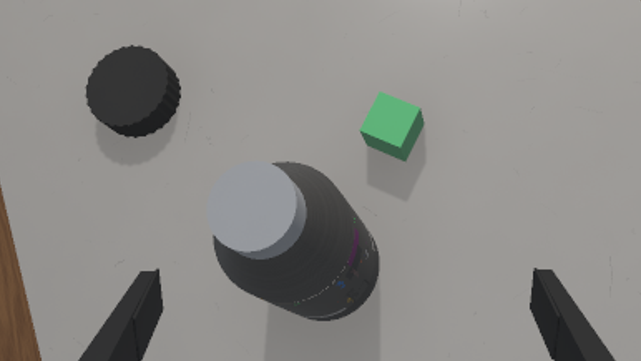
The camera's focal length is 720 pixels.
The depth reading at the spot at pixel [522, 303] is 311 millimetres.
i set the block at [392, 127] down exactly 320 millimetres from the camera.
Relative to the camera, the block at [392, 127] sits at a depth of 320 millimetres.
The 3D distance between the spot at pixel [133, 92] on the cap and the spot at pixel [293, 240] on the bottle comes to 163 millimetres.
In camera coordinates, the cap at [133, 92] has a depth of 360 millimetres.
